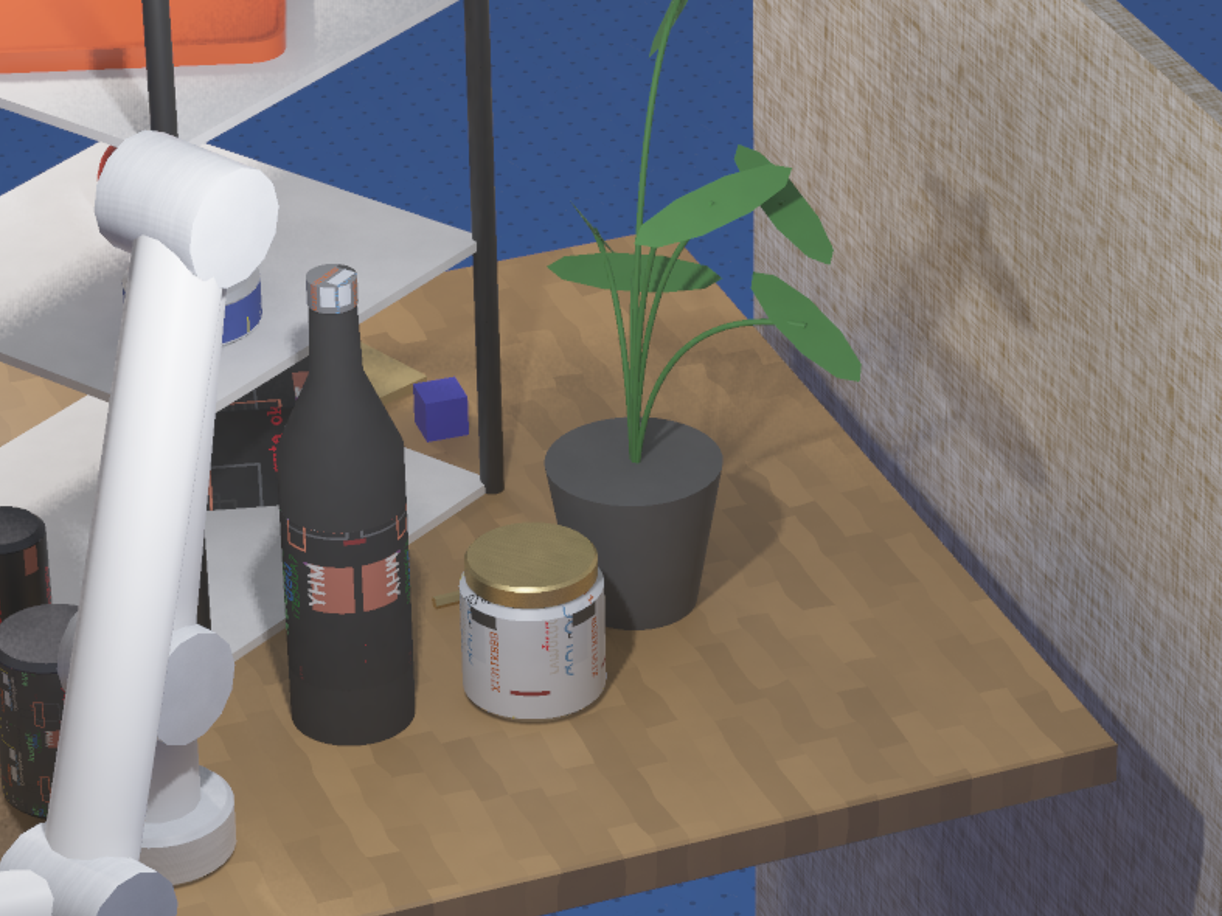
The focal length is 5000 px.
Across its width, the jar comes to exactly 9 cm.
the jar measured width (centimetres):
9
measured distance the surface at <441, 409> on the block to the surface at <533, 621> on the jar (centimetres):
38
